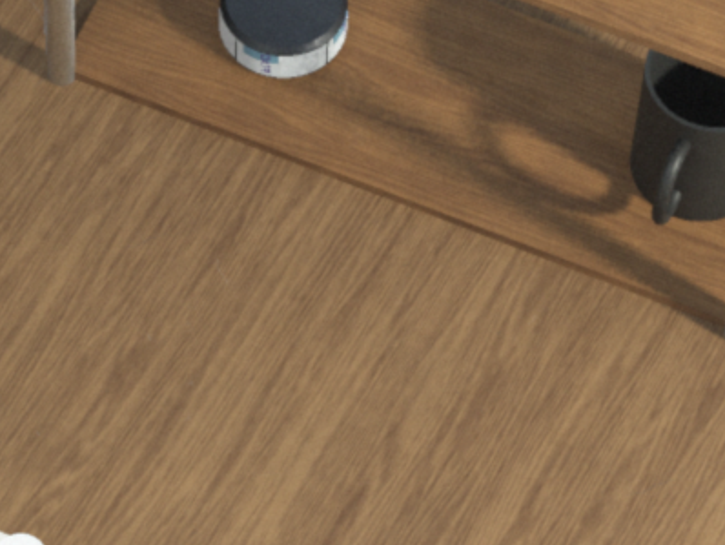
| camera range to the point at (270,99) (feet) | 9.9 |
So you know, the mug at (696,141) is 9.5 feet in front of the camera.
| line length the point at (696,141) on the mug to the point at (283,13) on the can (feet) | 1 |
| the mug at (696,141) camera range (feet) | 9.5 |
